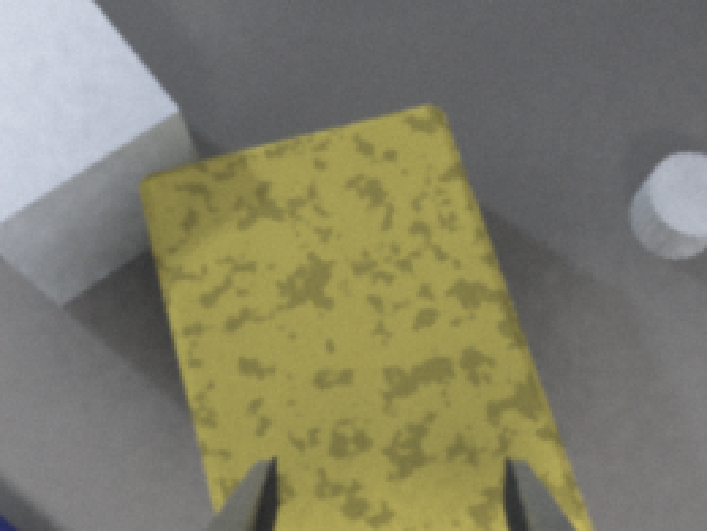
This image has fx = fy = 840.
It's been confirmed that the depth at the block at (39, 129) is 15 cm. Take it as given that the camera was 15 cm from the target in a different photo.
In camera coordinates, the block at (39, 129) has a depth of 15 cm.
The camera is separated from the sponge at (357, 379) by 14.4 cm.
